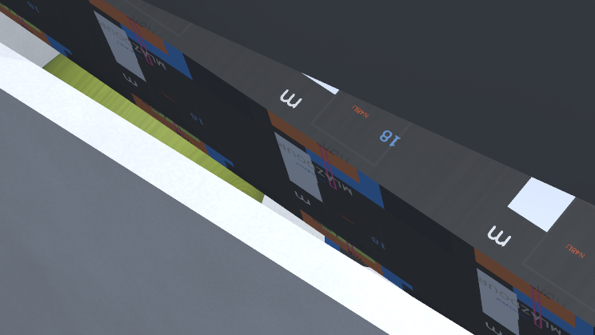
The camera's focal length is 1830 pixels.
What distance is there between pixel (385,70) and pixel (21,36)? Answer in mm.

221

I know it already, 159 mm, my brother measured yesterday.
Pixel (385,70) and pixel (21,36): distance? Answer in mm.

159

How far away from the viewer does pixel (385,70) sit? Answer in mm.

284

